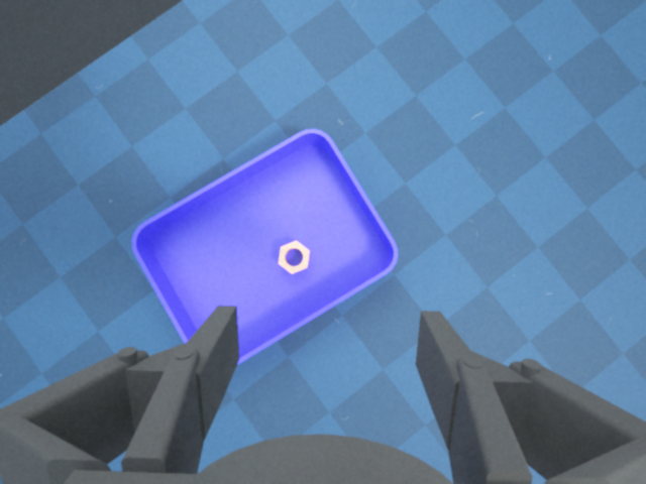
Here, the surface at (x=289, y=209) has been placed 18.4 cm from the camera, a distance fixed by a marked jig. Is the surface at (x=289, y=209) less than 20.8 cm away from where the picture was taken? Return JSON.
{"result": true}
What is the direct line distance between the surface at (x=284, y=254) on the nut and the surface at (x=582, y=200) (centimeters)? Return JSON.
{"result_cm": 15.6}
